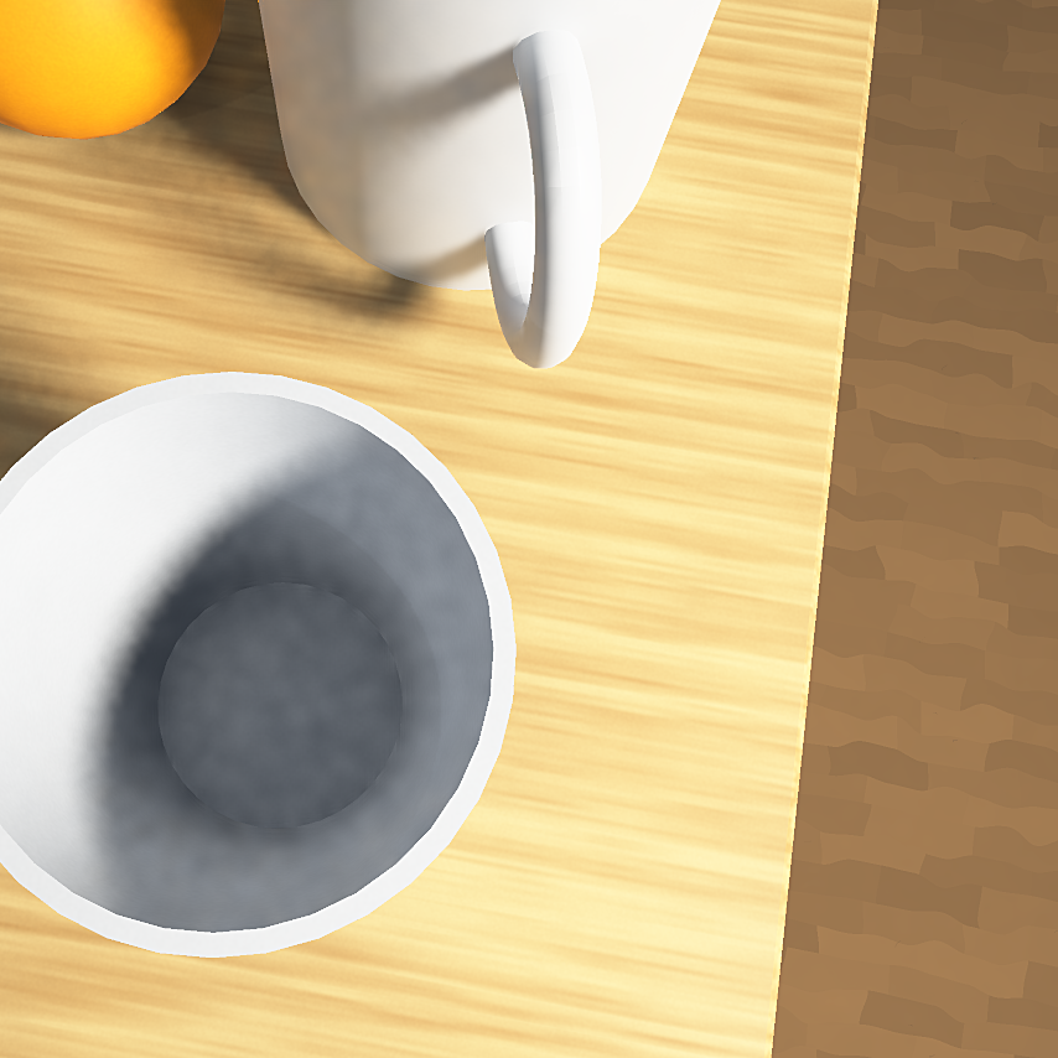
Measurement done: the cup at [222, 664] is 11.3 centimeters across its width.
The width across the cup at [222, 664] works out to 11.3 centimeters.
